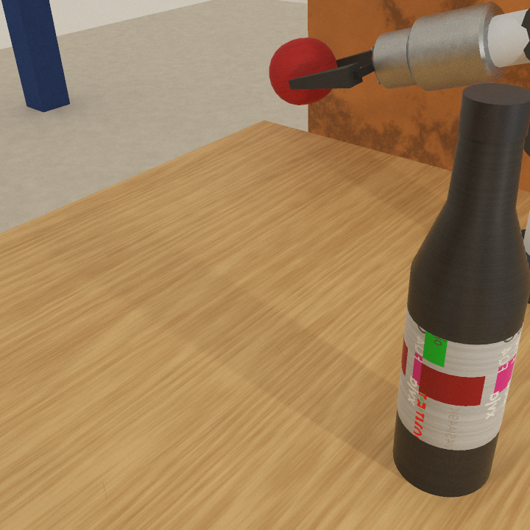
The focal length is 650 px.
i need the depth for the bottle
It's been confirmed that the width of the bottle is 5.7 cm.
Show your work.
Physical size ≈ 5.7 cm (given)
Edges: (409, 283), (529, 296)
Size in the image = √((529 − 409)² + (296 − 283)²) = 121 px
Depth = focal length × physical size / size in the image = 650 × 5.7 / 121 = 30.6 cm
